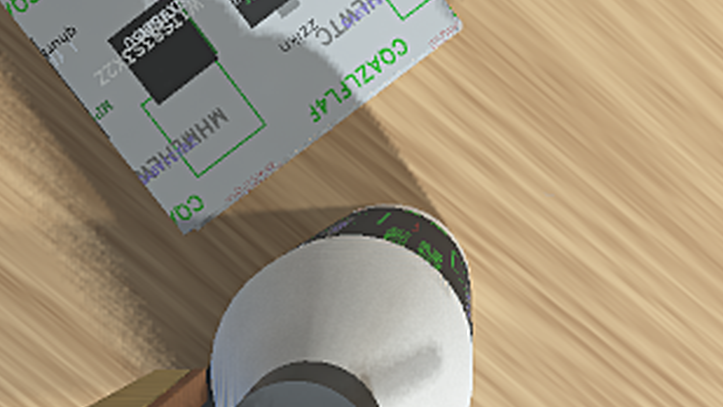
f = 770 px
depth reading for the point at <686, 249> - 29.8 cm
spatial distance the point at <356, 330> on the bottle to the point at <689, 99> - 19.3 cm
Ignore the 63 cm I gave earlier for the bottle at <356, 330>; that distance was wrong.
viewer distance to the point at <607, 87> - 29.7 cm
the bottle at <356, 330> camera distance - 17 cm
